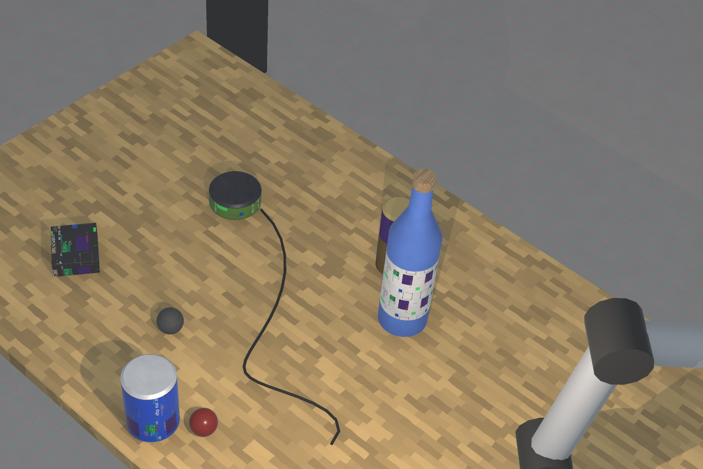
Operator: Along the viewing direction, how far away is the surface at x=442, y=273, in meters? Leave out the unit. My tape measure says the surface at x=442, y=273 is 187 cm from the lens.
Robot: 1.87
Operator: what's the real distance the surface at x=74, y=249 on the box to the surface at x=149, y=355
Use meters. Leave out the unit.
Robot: 0.31
